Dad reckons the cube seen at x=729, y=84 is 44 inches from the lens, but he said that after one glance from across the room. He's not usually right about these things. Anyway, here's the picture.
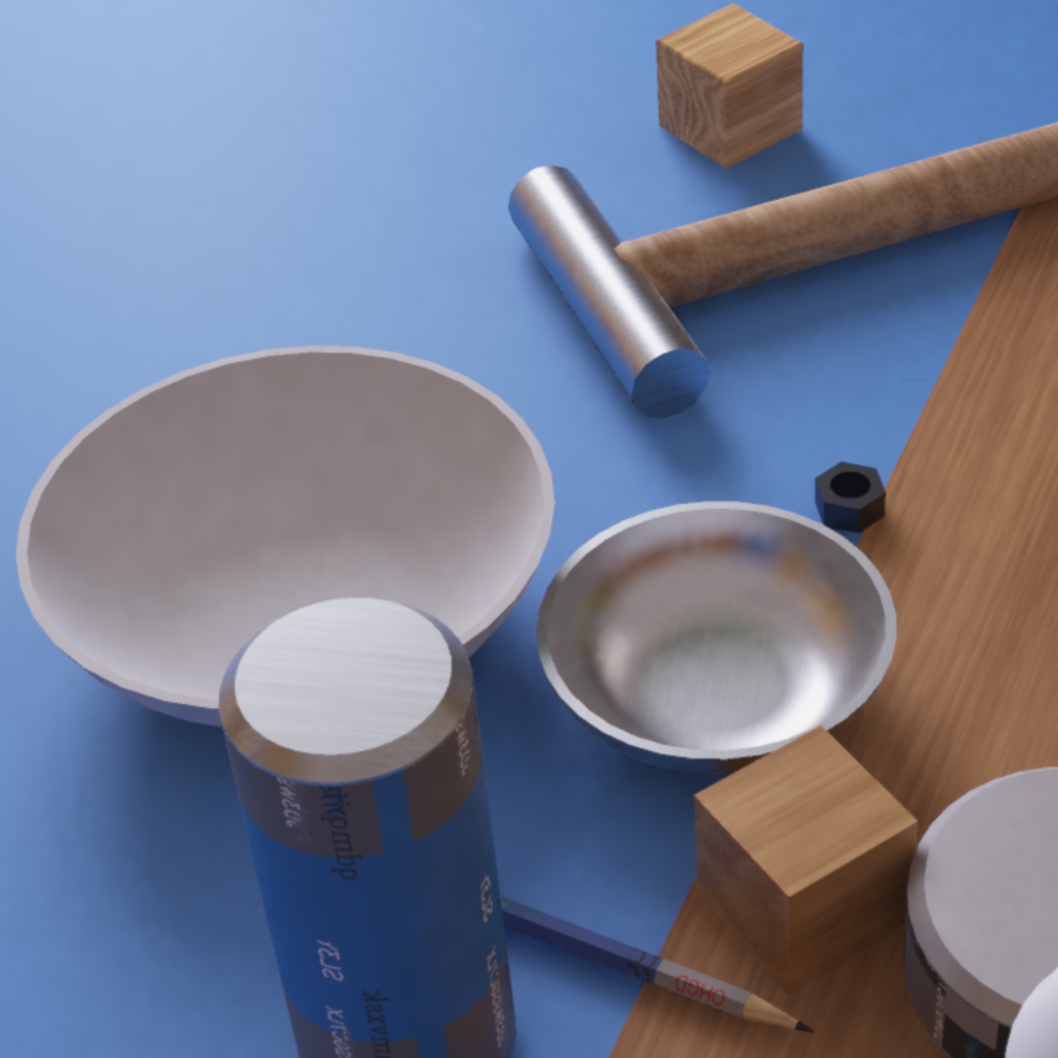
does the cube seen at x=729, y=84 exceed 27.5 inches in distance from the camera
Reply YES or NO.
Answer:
YES.
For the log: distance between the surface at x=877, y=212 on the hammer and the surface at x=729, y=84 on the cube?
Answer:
3 inches.
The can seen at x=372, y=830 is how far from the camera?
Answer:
19.7 inches.
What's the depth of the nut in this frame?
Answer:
29.1 inches.
